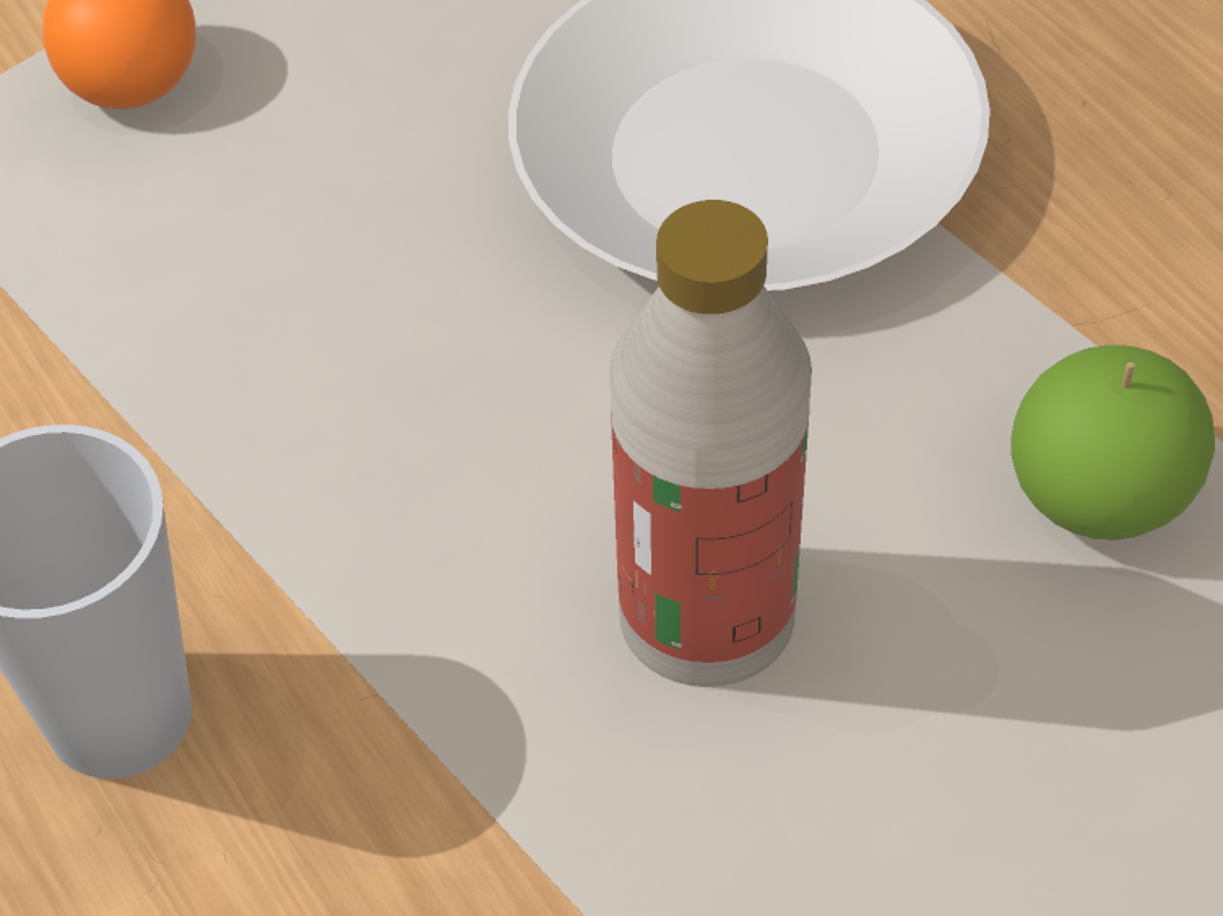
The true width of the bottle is 5.6 cm.
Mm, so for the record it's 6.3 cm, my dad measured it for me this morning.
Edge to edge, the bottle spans 6.3 cm.
